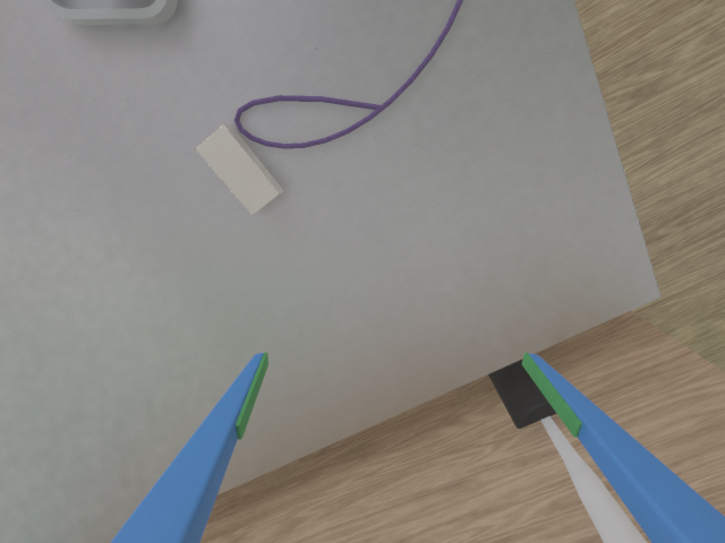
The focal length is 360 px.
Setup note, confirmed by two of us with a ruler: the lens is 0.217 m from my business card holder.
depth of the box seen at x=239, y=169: 0.36 m.
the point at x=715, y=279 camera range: 1.149 m.
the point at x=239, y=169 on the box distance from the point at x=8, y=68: 0.238 m.
